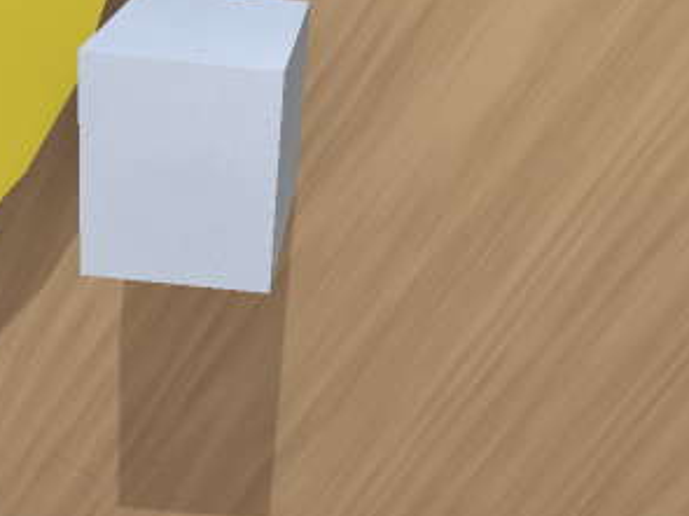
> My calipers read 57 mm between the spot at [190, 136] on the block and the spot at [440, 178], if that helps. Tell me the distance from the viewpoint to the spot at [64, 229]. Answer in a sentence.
That's 201 mm.
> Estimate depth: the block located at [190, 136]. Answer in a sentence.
It's 150 mm away.
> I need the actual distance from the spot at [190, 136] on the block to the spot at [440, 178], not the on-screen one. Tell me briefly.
From what you told me, 57 mm.
